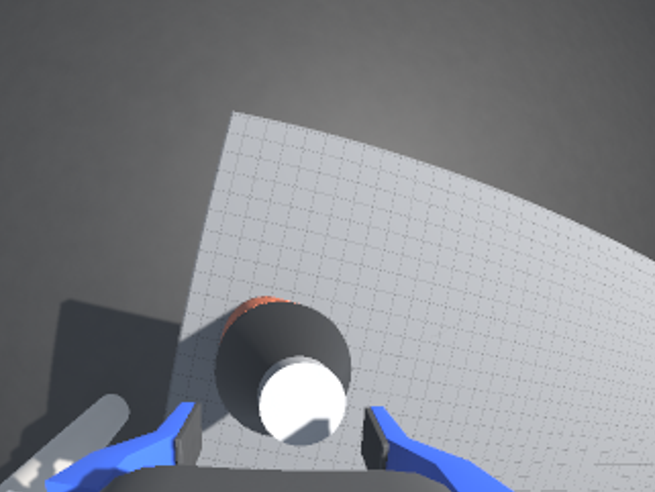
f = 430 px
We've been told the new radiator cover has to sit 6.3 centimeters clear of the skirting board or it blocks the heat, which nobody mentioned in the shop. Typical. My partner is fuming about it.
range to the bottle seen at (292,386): 13.8 centimeters.
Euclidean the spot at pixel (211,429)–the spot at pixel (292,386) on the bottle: 21.4 centimeters.
